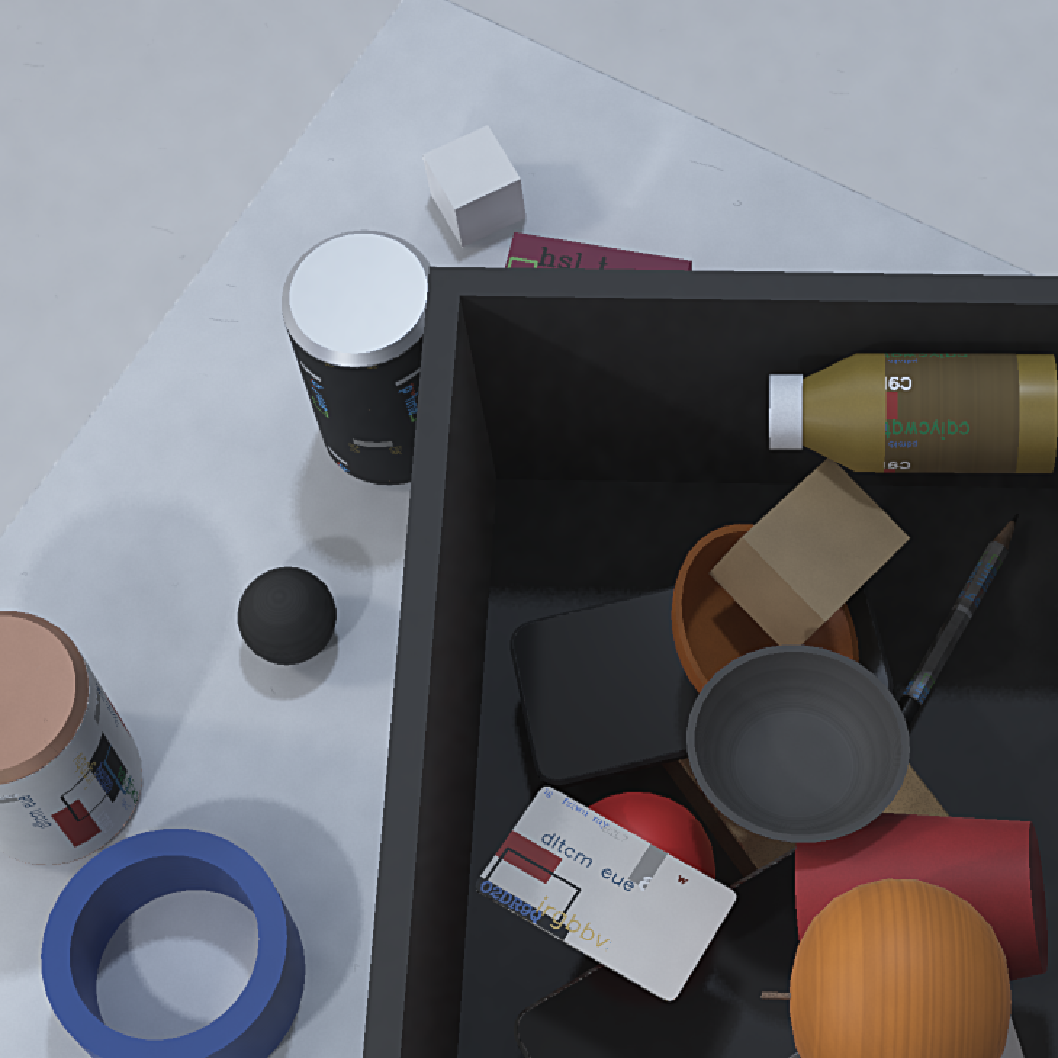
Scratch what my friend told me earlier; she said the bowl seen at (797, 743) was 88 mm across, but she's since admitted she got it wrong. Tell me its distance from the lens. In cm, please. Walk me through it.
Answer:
Real span ≈ 8.2 cm
Endpoints: (723, 668), (873, 818)
Span in pixels = sqrt((873 - 723)^2 + (818 - 668)^2) = 212 px
Focal length ≈ 2620 px
Depth = focal length * real span / span in pixels = 2620 * 8.2 / 212 = 101.3 cm
